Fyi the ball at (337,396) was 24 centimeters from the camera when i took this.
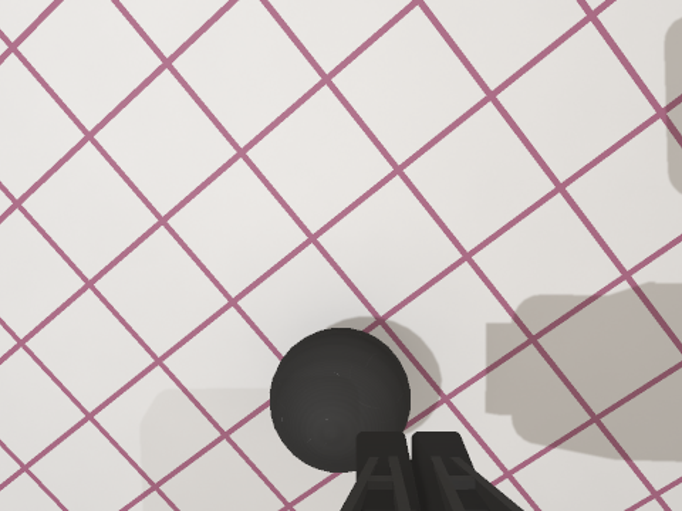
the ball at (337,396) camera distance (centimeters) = 24
